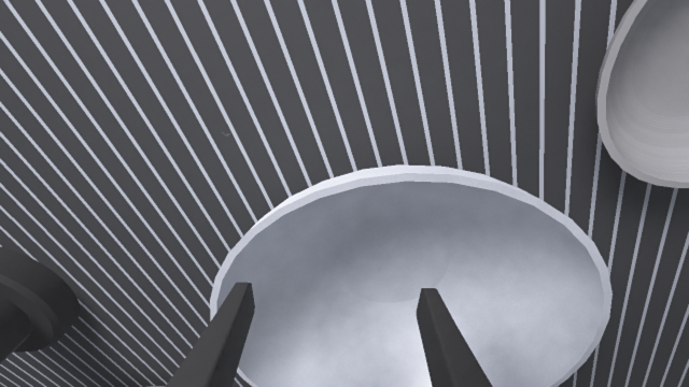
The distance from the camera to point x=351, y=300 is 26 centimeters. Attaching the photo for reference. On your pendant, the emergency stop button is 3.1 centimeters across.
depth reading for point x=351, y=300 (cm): 26
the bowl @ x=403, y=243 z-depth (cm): 22.8
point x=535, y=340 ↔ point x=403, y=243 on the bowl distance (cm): 11
